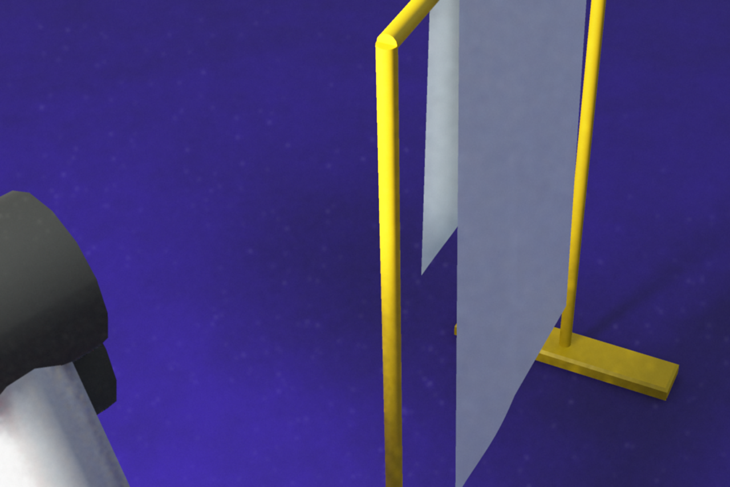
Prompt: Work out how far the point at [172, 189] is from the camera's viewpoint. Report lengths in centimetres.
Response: 114 centimetres

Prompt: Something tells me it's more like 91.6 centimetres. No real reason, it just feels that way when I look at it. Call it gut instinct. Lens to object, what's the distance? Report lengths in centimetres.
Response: 114 centimetres

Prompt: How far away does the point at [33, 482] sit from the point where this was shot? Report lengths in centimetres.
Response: 47.5 centimetres

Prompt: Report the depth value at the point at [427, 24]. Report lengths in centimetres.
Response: 133.6 centimetres

